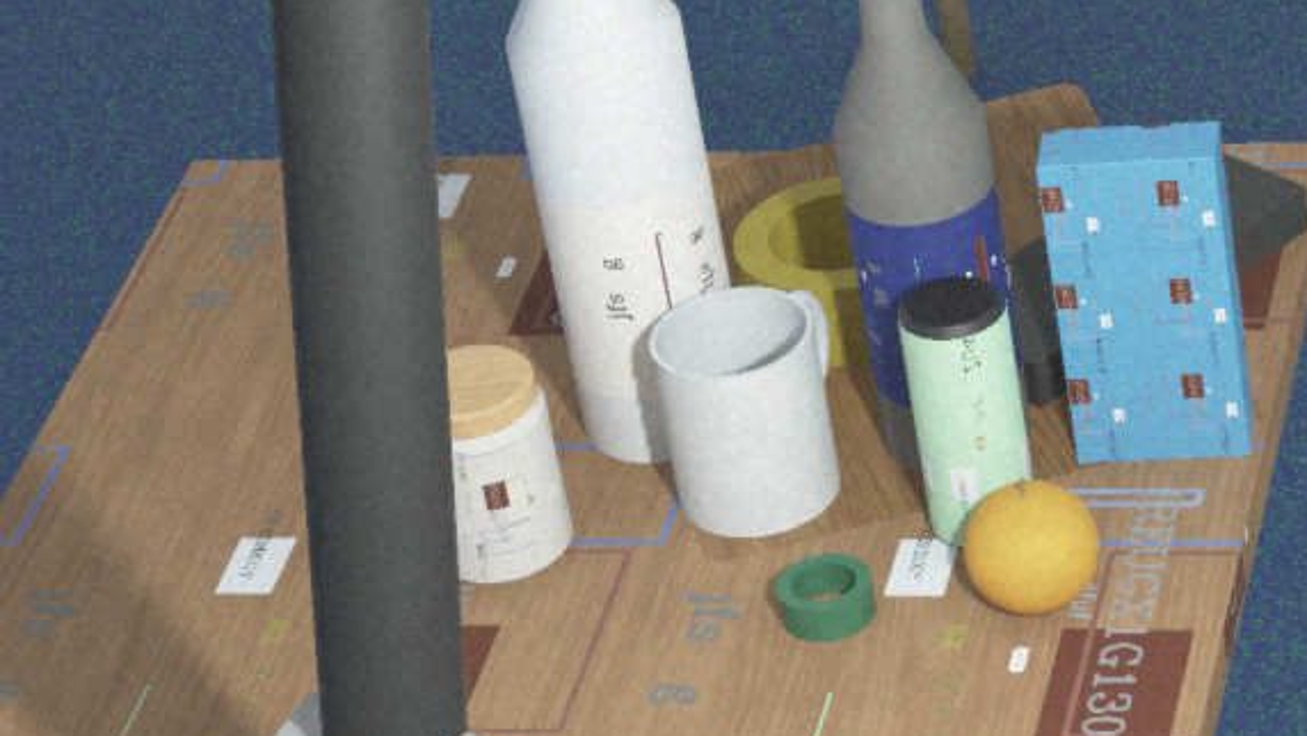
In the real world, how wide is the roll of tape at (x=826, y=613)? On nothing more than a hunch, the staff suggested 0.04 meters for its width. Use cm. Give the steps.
Distance ≈ 245.0 cm
Opposite edges: (779, 607), (871, 588)
Span in the image = √((871 - 779)² + (607 - 588)²) = 94 px
Focal length ≈ 5050 px
True span = distance · span in the image / focal length = 245.0 · 94 / 5050 = 4.6 cm
